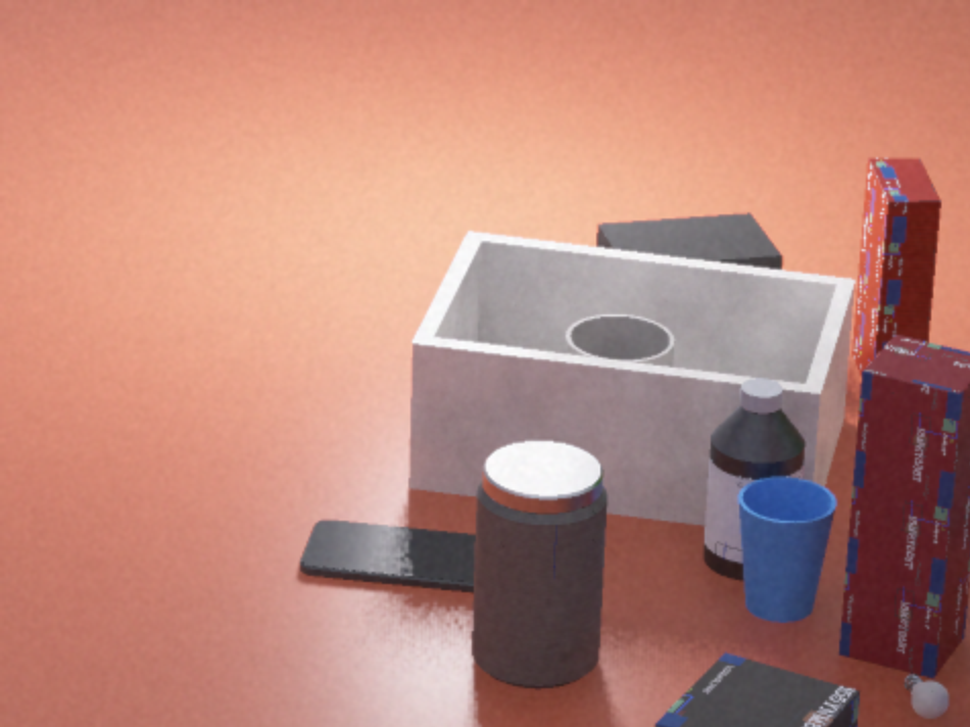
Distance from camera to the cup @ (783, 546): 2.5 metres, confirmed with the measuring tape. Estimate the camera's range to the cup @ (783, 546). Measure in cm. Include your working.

Distance = 250.0 cm (as stated)
There's nothing to calculate: the depth is 250.0 cm.
